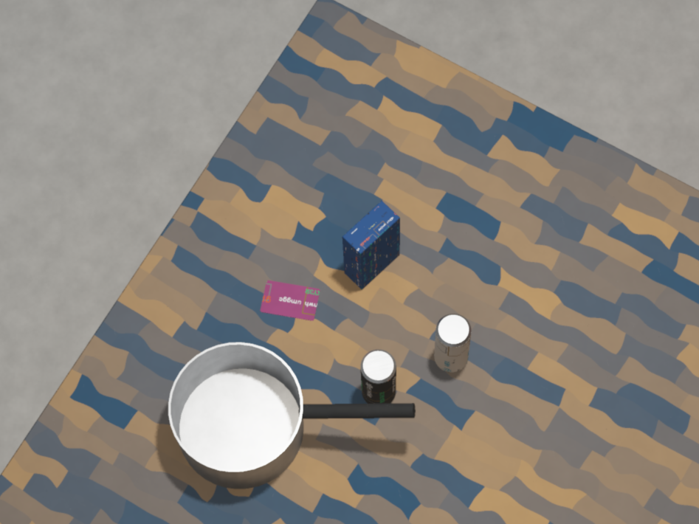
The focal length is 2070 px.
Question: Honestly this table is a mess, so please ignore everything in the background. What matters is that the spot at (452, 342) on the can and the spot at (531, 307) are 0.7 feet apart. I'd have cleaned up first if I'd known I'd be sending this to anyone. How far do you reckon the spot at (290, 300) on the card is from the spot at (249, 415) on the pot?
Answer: As the crow flies, the spot at (290, 300) on the card to the spot at (249, 415) on the pot is 0.7 feet.

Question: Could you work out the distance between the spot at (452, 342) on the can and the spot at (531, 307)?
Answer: A string stretched from the spot at (452, 342) on the can to the spot at (531, 307) would measure 0.7 feet.

